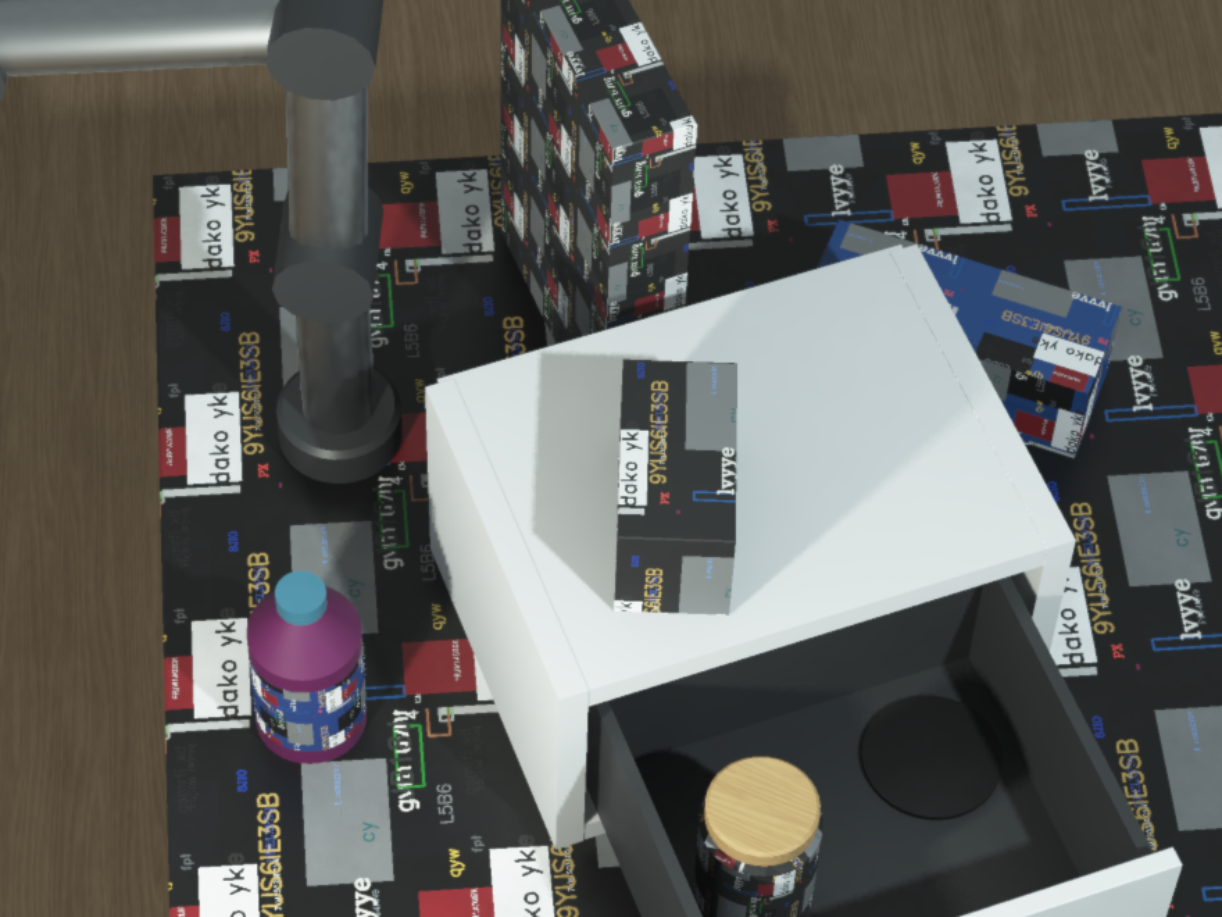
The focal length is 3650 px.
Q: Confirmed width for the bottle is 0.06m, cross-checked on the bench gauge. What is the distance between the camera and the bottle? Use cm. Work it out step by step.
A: Actual size = 6.0 cm (given)
Opposite edges: (249, 672), (363, 662)
Apparent size = √((363 − 249)² + (672 − 662)²) = 114 px
Distance = focal length × actual size ÷ apparent size = 3650 × 6.0 ÷ 114 = 192.1 cm
